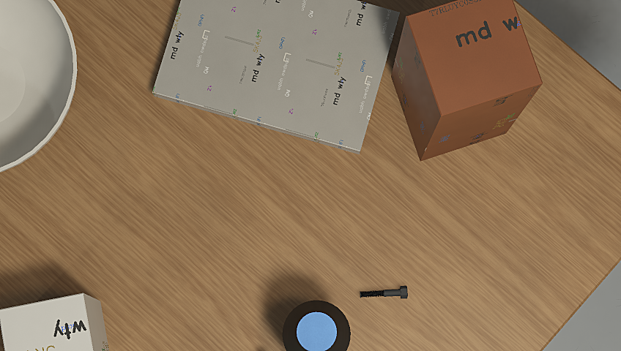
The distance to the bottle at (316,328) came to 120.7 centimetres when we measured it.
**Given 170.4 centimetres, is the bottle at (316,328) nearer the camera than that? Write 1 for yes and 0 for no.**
1

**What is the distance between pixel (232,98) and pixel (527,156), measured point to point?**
27.7 centimetres.

